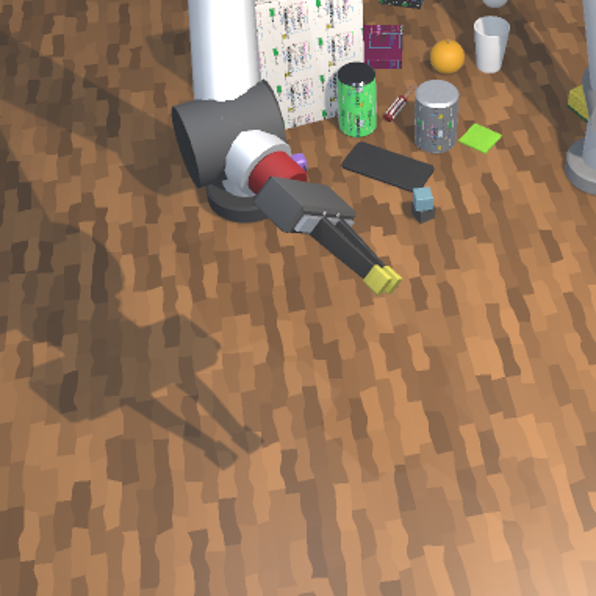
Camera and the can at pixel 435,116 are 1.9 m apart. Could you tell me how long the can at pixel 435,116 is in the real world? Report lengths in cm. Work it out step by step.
Depth ≈ 190.0 cm (as stated)
Edges: (436, 80), (436, 152)
Size in the image = 152 - 80 = 72 px
Focal length ≈ 1090 px
Physical size = depth * size in the image / focal length = 190.0 * 72 / 1090 = 12.6 cm
